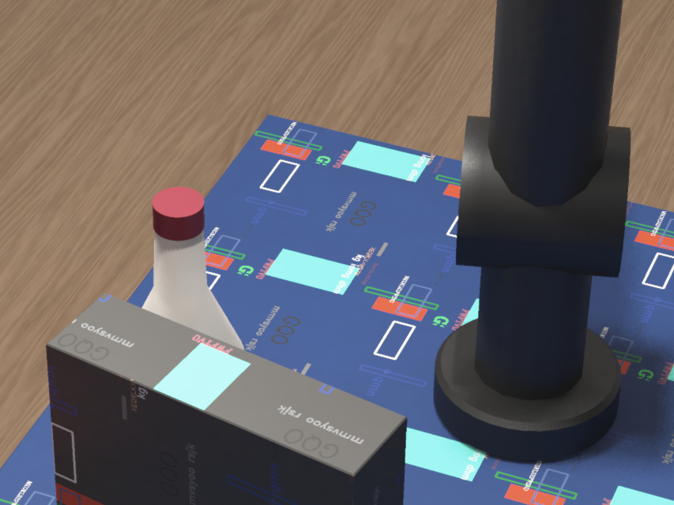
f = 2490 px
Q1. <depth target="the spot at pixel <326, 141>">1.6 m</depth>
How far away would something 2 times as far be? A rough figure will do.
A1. 3.2 m

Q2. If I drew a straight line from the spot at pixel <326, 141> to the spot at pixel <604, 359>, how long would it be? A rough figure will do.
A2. 0.3 m

